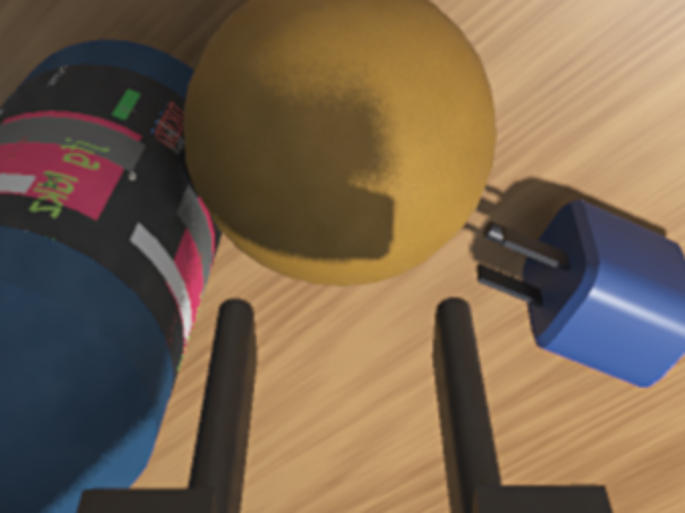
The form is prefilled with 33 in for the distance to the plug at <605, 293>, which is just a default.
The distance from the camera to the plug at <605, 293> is 8.1 in.
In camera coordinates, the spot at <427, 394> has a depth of 11.1 in.
